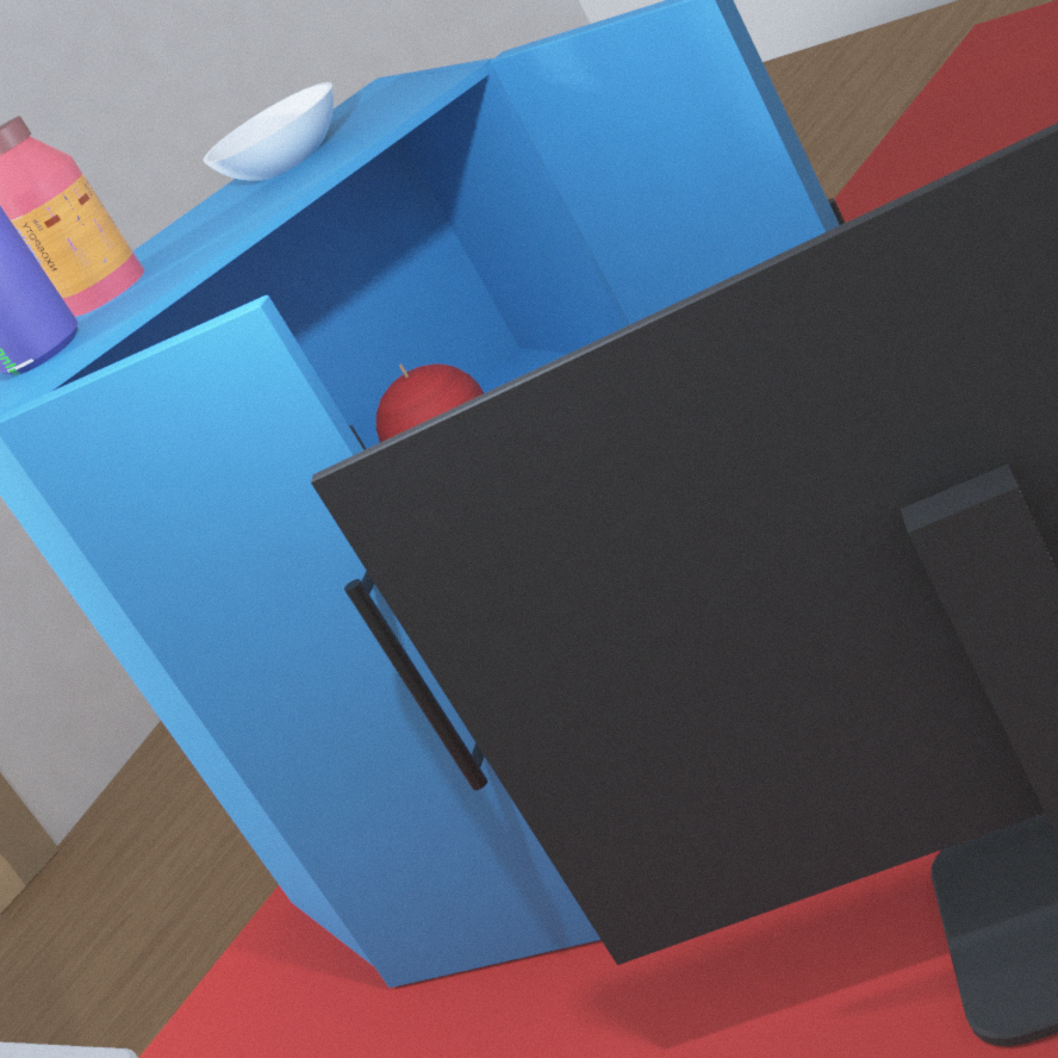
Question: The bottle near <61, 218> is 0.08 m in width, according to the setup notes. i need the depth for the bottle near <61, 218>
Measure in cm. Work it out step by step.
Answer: Physical size ~ 8.0 cm (given)
Edges: (22, 235), (92, 188)
Size in the image = sqrt((92 - 22)**2 + (235 - 188)**2) = 84 px
Focal length ~ 1870 px
Depth = focal length * physical size / size in the image = 1870 * 8.0 / 84 = 178.1 cm
